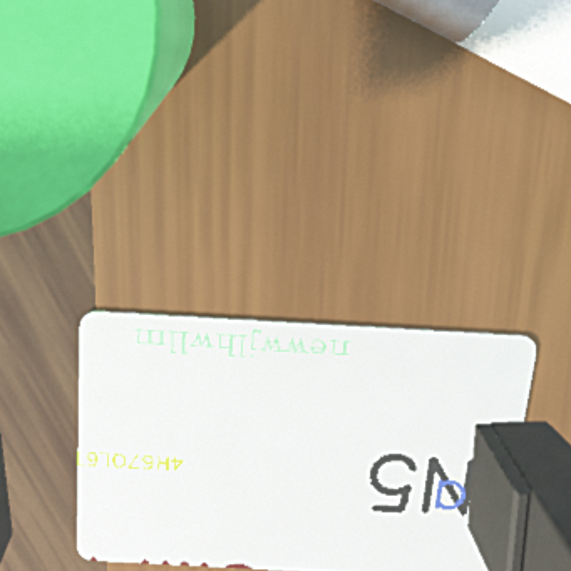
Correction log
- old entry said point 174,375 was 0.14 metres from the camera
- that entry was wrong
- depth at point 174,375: 0.156 metres
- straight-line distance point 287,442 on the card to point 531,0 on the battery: 0.09 metres
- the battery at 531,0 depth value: 0.121 metres
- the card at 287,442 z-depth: 0.162 metres
